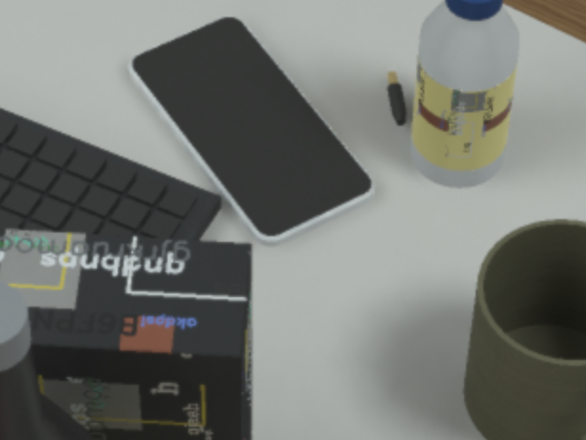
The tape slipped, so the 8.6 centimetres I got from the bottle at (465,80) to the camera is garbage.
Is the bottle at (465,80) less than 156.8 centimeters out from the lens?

Yes.

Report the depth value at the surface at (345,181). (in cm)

Roughly 126.7 centimeters.

